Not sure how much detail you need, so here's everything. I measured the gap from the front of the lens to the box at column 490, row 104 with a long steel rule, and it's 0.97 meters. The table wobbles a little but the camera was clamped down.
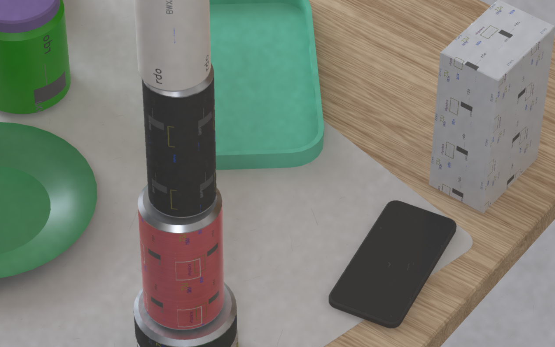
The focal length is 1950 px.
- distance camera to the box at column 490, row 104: 0.97 meters
